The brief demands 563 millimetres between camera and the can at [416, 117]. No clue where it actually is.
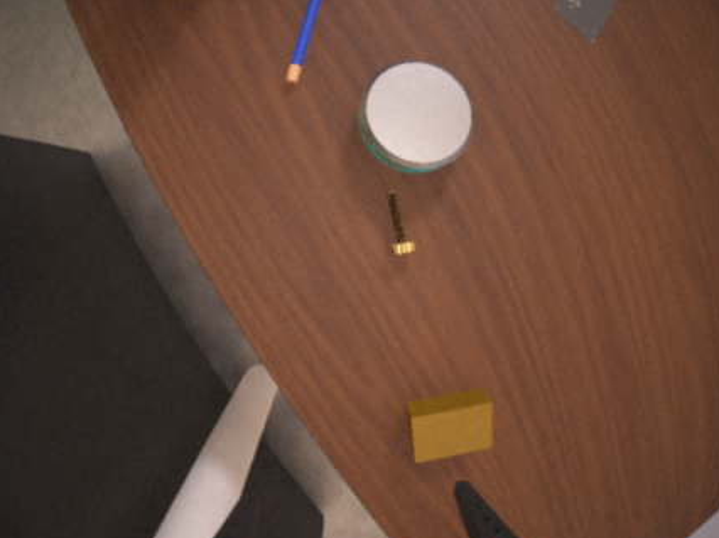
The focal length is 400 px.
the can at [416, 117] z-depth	270 millimetres
